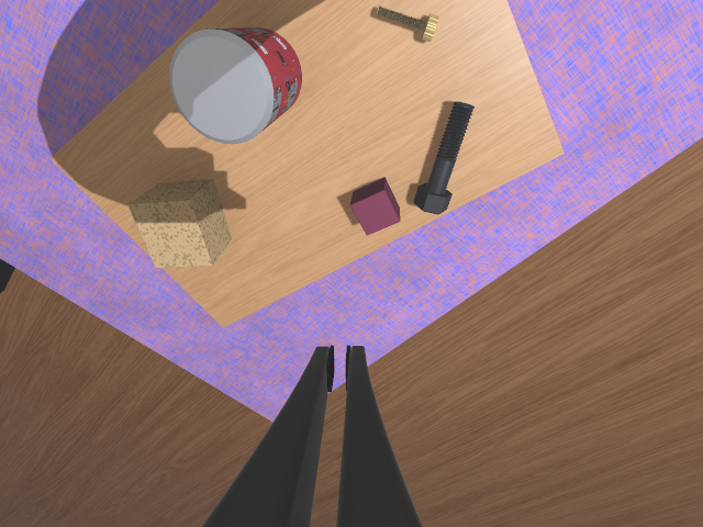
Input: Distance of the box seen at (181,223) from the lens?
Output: I'd estimate 0.38 meters.
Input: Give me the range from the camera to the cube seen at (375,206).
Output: I'd say 0.38 meters.
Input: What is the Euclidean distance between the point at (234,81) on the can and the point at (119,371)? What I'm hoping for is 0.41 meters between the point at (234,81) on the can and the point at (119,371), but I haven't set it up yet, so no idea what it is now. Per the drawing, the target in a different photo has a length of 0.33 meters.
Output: About 2.07 meters, straight-line.
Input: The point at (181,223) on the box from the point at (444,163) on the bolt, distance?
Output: I get 0.26 meters.
